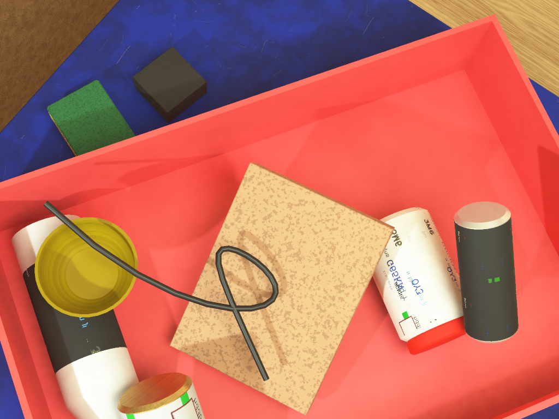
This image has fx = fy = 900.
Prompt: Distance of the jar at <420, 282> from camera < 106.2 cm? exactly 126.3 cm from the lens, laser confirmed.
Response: no

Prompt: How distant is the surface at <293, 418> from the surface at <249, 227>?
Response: about 28.9 cm

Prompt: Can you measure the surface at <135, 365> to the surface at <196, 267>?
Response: about 17.2 cm

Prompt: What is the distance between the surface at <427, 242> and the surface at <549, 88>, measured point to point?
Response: about 134.1 cm

